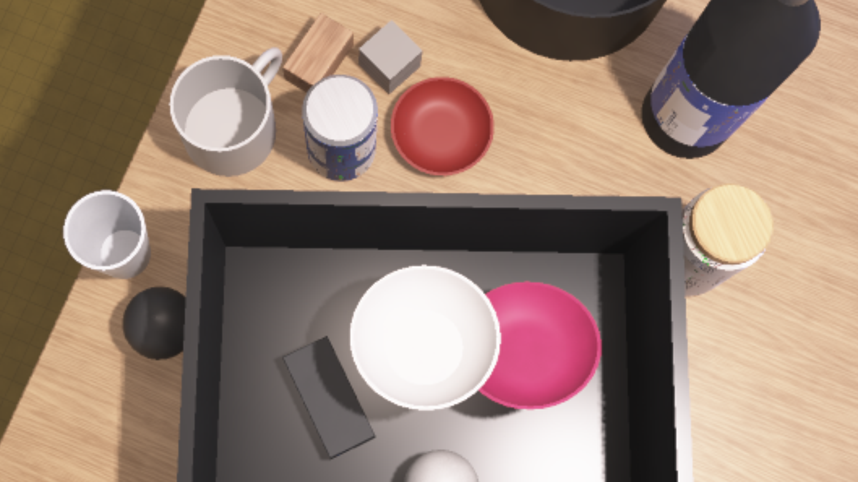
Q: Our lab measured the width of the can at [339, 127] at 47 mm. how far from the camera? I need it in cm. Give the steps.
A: Actual size = 4.7 cm, as given
Opposite edges: (304, 128), (375, 128)
Size in the image = 375 - 304 = 71 px
Focal length ≈ 1230 px
Distance = focal length * actual size / size in the image = 1230 * 4.7 / 71 = 81.4 cm
